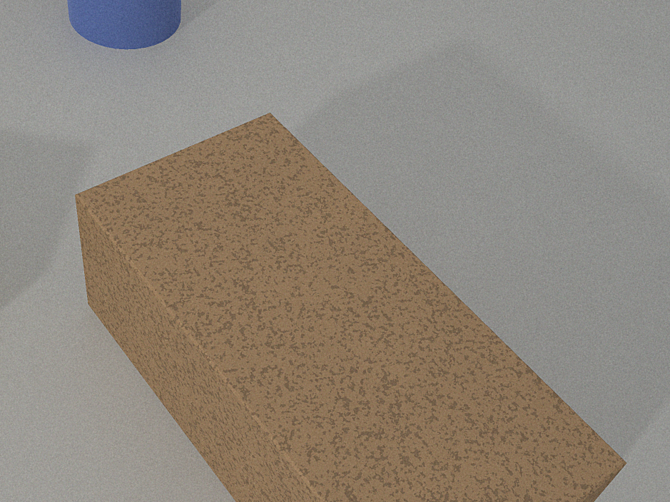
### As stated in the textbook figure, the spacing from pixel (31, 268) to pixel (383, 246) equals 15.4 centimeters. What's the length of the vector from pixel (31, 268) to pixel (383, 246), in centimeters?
15.4 centimeters

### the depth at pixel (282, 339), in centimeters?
28.6 centimeters

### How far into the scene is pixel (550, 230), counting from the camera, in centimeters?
42.8 centimeters

